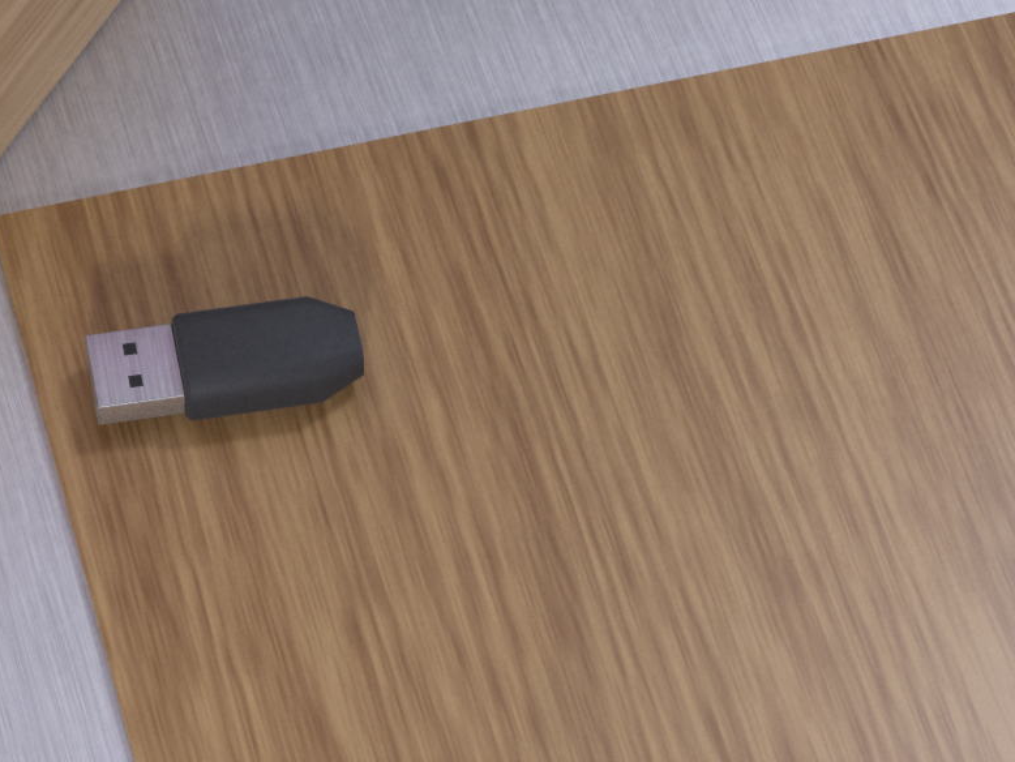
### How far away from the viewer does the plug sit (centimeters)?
roughly 57.7 centimeters

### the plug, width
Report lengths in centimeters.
roughly 1.5 centimeters

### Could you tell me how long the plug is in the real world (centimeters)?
roughly 3.7 centimeters

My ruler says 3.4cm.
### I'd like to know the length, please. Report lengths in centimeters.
3.4 centimeters

